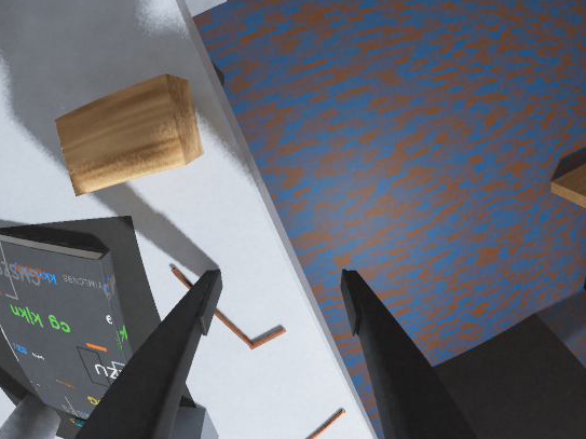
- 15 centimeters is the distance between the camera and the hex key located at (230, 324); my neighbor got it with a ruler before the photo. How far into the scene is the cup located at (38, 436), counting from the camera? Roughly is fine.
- around 16 centimeters
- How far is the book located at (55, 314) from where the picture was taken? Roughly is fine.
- around 13 centimeters
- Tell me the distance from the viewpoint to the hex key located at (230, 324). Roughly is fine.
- 15 centimeters
